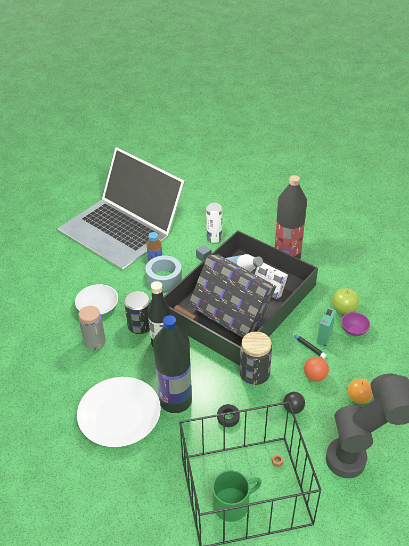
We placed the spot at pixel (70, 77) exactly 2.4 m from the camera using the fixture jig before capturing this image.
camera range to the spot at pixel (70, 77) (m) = 2.4
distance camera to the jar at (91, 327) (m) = 1.4
